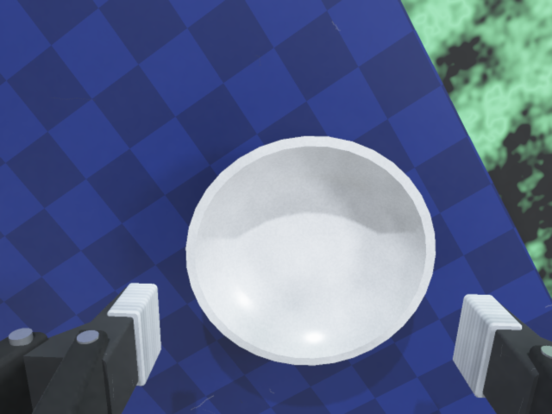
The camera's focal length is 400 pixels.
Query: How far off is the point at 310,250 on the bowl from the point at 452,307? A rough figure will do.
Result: 0.06 metres
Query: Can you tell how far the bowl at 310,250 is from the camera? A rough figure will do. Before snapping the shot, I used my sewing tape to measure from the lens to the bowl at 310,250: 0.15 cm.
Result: About 0.15 metres, going by the photo. Is 0.15 cm a typo?
